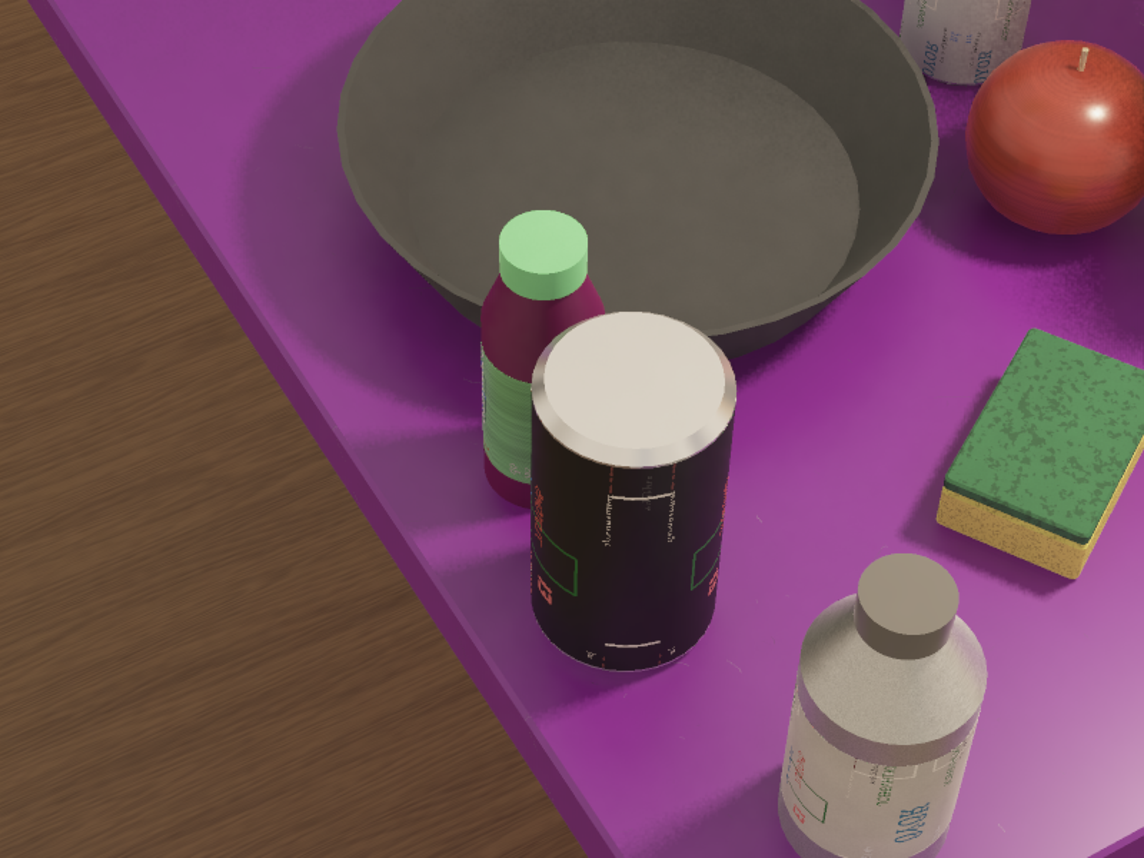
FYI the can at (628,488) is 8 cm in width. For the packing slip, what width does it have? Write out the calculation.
Real span ~ 8.0 cm, as given
No estimate is needed, so the answer is 8.0 cm.
